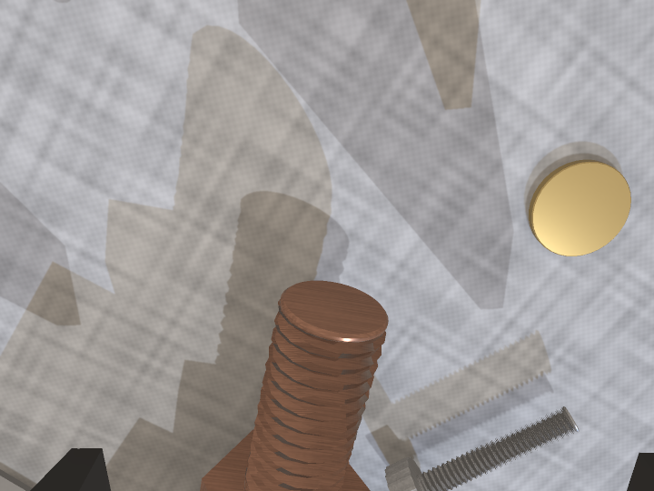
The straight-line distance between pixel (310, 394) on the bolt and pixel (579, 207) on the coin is 6.2 cm.
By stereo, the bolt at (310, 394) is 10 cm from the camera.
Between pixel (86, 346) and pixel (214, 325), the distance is 2.9 cm.
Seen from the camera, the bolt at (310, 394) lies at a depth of 10 cm.
